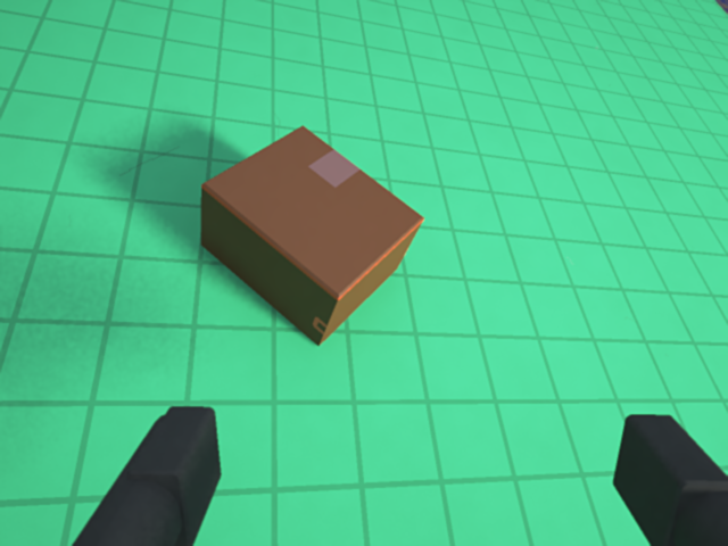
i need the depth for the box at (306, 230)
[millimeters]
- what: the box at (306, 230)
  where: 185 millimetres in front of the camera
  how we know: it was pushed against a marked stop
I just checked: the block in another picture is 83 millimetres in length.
185
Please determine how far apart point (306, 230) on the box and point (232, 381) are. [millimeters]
61
